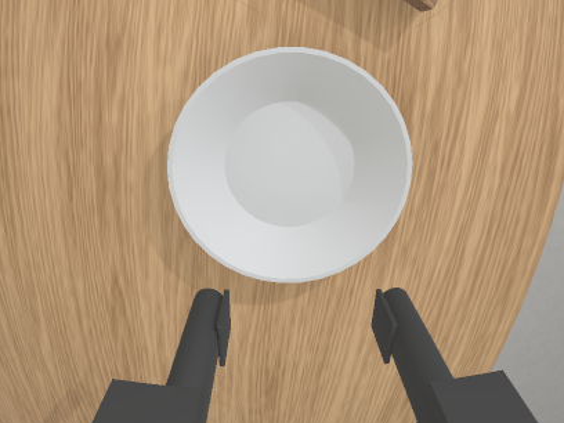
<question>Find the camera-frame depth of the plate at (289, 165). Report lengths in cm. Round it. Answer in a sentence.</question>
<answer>Along the camera's viewing axis, the plate at (289, 165) is 24 cm out.</answer>
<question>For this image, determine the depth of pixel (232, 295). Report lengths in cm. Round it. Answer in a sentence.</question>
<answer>The camera is separated from pixel (232, 295) by 27 cm.</answer>
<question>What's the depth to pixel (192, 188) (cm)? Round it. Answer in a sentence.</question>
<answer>Measured from the camera, pixel (192, 188) is 23 cm away.</answer>
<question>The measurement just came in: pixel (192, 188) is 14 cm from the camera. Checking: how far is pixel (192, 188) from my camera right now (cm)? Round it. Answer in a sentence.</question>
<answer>The distance between the lens and pixel (192, 188) is 14 cm.</answer>
